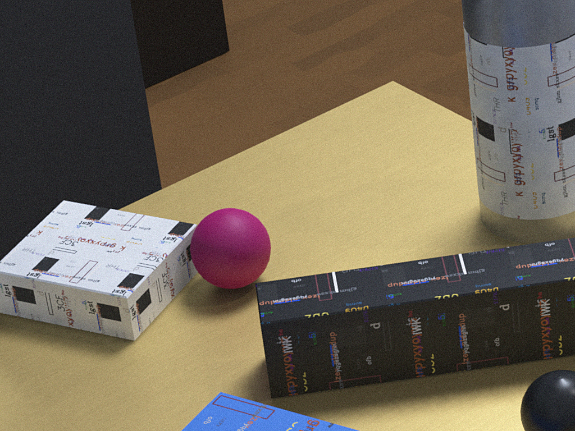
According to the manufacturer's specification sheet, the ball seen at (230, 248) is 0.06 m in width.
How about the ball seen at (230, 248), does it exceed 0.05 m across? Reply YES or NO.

YES

